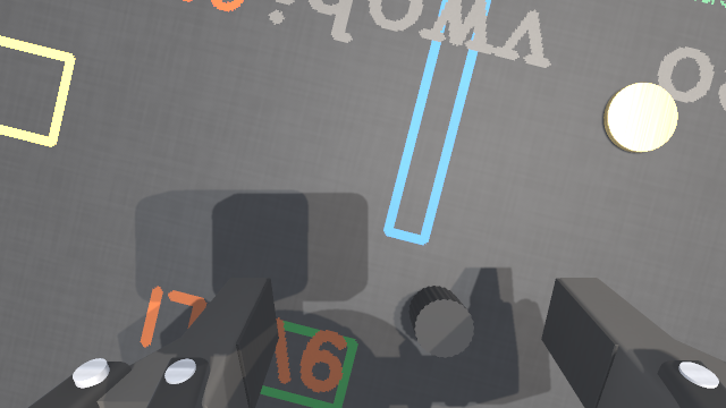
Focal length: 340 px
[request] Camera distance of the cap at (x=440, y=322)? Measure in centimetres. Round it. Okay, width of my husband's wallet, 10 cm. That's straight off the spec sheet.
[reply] 10 cm
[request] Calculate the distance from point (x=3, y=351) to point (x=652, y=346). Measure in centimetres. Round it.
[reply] 20 cm
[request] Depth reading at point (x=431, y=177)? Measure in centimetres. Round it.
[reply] 12 cm
